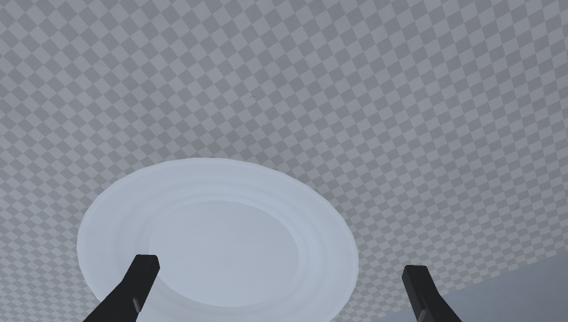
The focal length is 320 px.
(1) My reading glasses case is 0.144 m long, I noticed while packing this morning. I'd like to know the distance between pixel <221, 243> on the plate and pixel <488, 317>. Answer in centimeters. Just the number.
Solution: 209.4
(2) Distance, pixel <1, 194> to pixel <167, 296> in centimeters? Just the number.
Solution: 16.1
